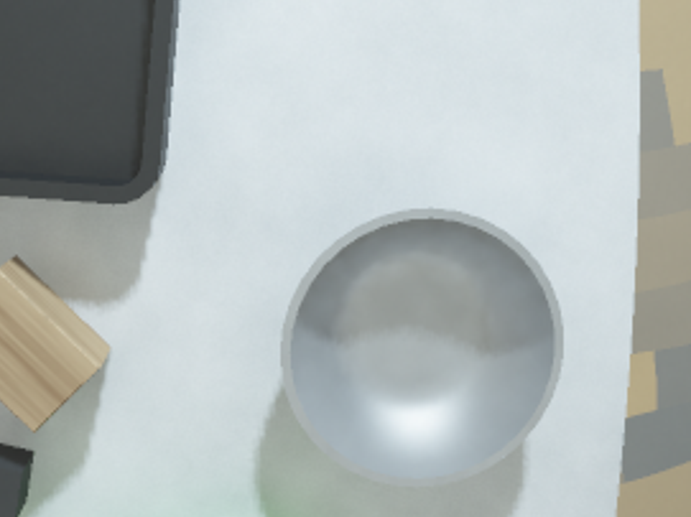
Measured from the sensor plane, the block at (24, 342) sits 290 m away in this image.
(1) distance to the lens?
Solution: 290 m can't be right. It looks like about 290 mm.
